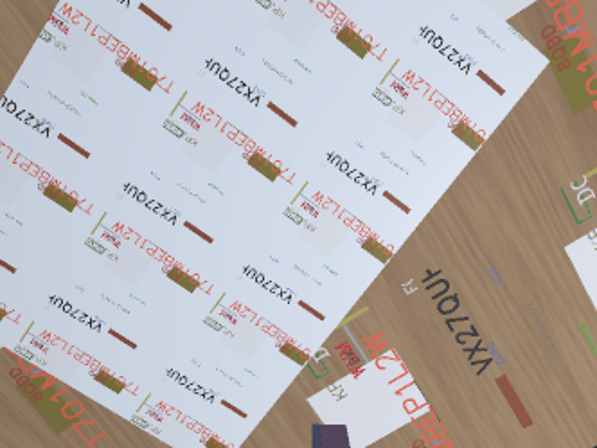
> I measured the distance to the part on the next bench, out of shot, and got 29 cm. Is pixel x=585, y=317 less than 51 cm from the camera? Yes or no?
Yes.
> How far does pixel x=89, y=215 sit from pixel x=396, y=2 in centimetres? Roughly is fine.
~19 cm.
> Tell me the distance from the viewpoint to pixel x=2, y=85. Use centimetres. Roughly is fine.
~35 cm.
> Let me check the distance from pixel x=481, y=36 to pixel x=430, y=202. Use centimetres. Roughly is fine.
~9 cm.
